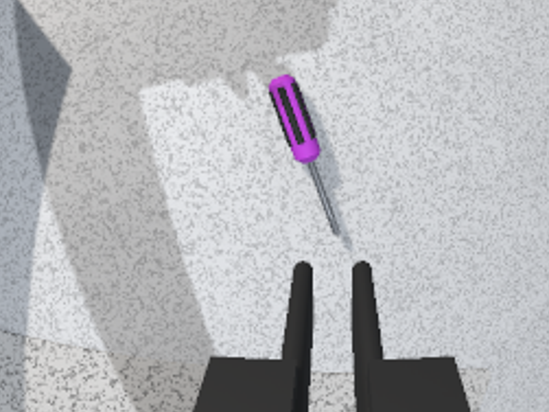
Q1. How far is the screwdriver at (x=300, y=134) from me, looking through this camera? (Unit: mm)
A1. roughly 192mm

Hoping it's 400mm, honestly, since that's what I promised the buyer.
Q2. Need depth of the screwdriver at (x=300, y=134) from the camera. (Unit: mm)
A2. roughly 192mm

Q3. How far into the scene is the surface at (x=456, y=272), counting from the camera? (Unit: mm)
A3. roughly 237mm

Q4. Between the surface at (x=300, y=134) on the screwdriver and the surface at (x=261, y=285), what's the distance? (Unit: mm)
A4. roughly 79mm

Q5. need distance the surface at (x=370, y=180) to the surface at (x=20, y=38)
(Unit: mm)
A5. roughly 194mm

